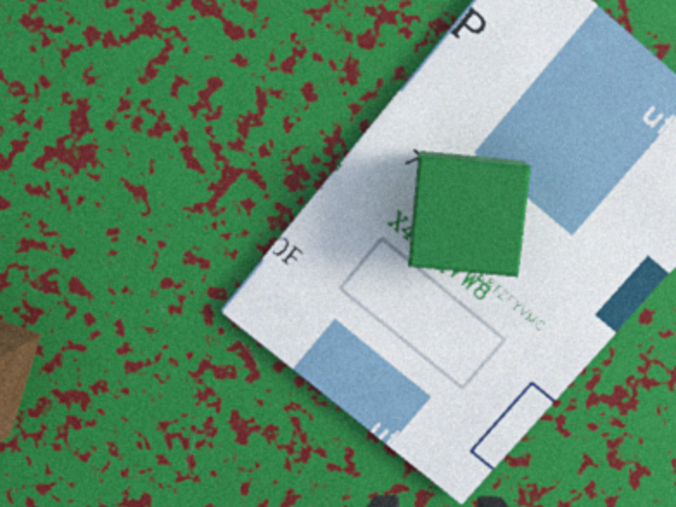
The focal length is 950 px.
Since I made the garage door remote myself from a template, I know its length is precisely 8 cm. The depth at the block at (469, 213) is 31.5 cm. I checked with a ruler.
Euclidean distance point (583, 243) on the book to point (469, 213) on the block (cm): 6
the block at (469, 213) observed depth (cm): 31.5
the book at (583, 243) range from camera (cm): 35
